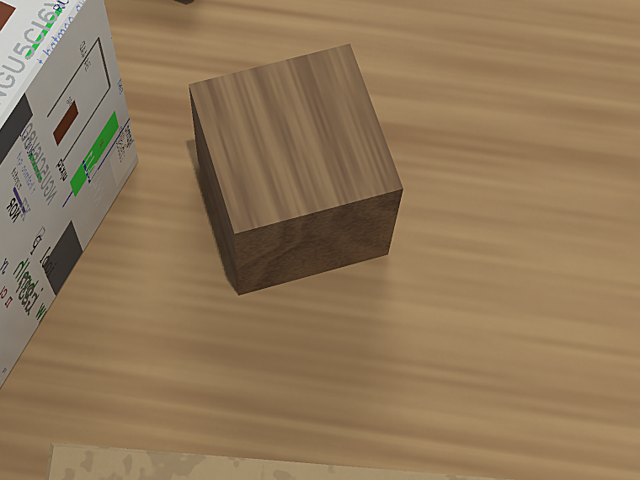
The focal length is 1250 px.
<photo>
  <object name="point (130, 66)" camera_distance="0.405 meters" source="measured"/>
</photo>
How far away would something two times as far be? 0.81 meters
